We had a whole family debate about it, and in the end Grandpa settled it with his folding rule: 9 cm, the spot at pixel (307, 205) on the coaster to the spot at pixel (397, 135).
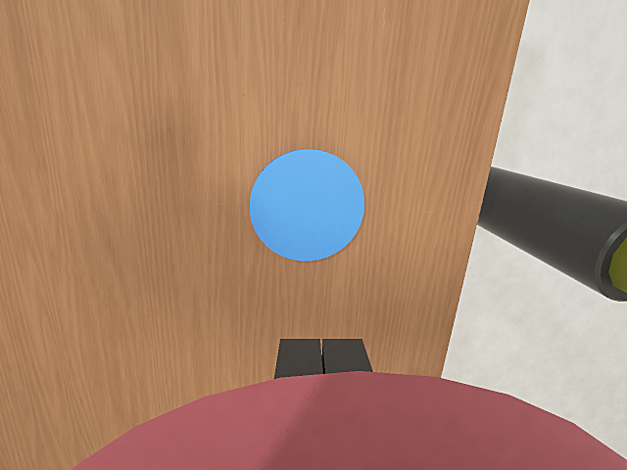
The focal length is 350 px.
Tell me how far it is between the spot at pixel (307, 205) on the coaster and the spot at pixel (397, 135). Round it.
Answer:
9 cm.
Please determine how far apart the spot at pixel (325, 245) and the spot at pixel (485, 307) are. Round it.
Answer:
About 116 cm.
